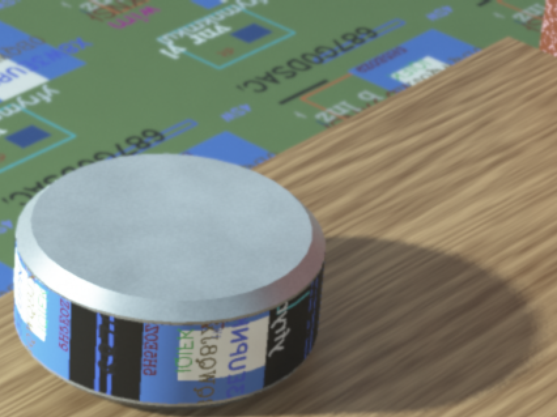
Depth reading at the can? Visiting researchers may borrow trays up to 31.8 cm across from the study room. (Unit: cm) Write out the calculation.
Physical size ≈ 8.3 cm
Endpoints: (15, 282), (322, 282)
Size in the image = 322 − 15 = 307 px
Focal length ≈ 2450 px
Distance from the camera = focal length × physical size ÷ size in the image = 2450 × 8.3 ÷ 307 = 66.2 cm
